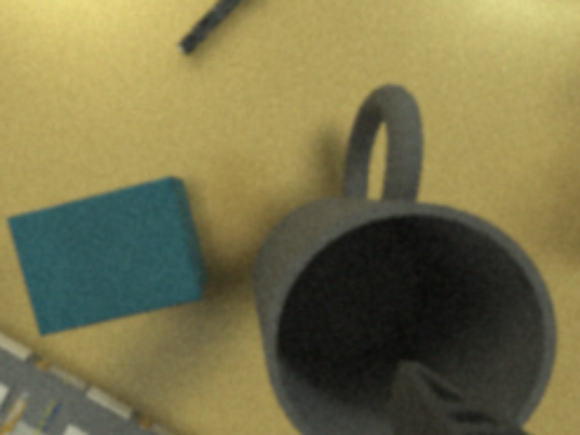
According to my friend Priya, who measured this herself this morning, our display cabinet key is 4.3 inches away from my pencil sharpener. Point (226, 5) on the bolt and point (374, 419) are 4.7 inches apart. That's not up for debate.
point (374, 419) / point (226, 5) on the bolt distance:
4.7 inches
